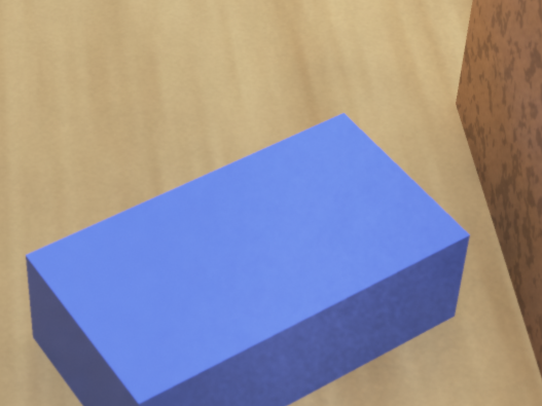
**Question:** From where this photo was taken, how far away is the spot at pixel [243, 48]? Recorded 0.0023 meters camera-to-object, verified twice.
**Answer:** Roughly 0.274 meters. The 0.0023 meters figure must have the wrong number or unit.

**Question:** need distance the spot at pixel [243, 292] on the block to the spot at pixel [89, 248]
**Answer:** 0.022 meters

